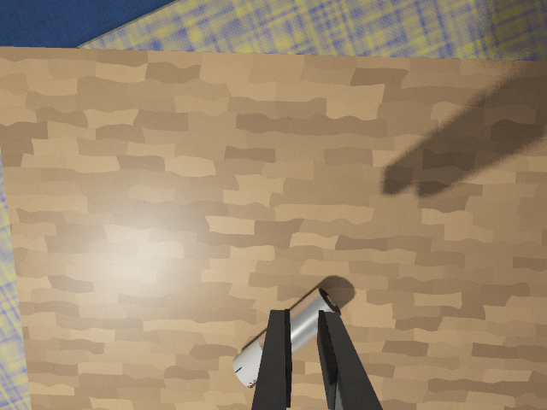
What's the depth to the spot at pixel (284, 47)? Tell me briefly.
The depth of the spot at pixel (284, 47) is 19.5 cm.
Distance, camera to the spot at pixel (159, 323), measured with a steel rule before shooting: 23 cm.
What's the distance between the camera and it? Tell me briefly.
The spot at pixel (159, 323) sits 23 cm from the camera.
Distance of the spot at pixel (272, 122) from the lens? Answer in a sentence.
Measured from the camera, the spot at pixel (272, 122) is 20.3 cm away.
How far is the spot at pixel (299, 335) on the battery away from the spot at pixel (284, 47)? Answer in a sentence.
A string stretched from the spot at pixel (299, 335) on the battery to the spot at pixel (284, 47) would measure 16 cm.
